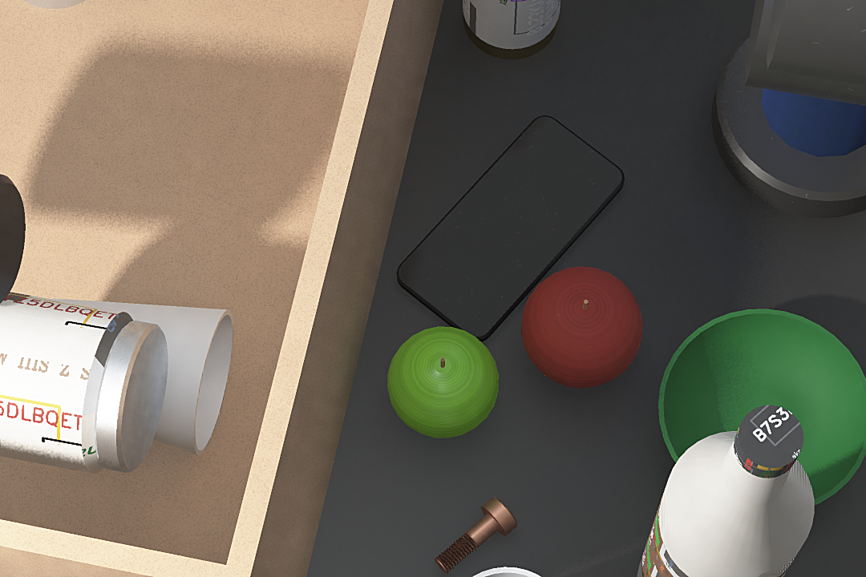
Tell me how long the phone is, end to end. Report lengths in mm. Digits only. 148
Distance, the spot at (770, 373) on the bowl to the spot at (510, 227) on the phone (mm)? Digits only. 185
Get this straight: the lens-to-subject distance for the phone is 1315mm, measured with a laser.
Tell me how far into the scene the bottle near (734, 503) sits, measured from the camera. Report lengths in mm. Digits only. 1020
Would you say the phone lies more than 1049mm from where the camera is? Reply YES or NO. YES
